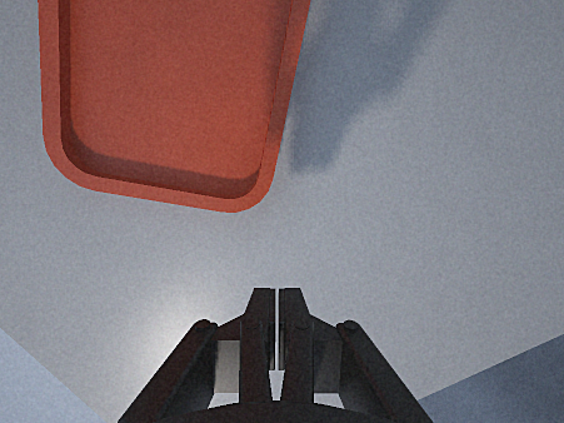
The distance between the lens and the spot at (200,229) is 0.158 meters.
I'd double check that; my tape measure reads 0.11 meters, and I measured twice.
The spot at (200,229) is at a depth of 0.11 meters.
